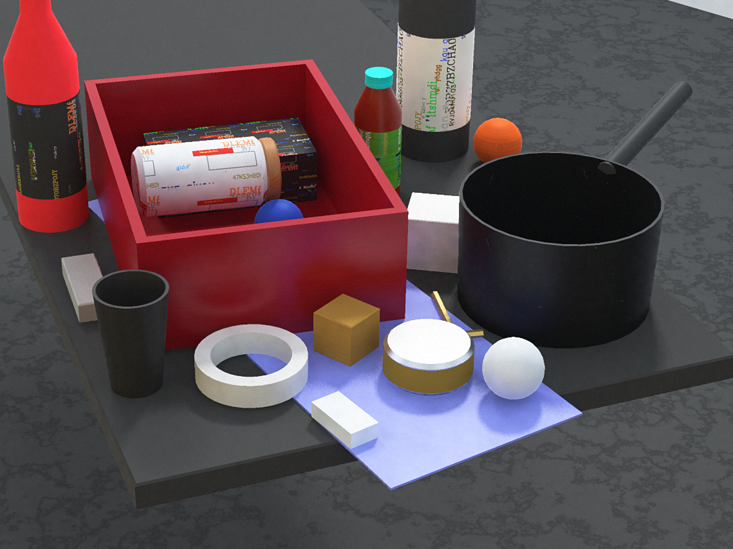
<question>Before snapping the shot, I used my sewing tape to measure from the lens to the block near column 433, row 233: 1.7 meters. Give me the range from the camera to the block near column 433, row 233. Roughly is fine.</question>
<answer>1.7 meters</answer>
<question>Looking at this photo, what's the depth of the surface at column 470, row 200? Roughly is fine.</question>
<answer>1.7 meters</answer>
